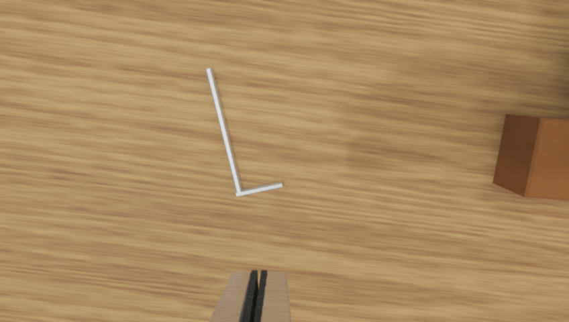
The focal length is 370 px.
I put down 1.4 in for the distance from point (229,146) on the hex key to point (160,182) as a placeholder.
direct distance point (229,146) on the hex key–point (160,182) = 1.9 in.
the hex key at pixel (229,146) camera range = 8.6 in.
